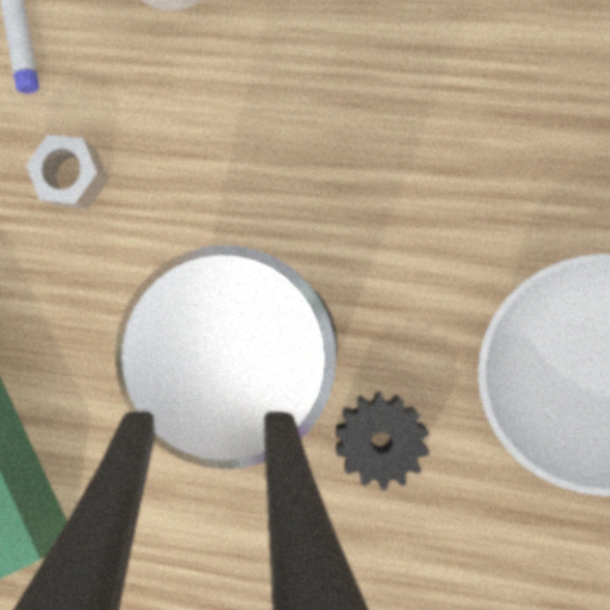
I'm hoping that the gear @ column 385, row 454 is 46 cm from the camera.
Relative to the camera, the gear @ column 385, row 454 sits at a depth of 29 cm.
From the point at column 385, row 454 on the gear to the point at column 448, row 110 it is 17 cm.
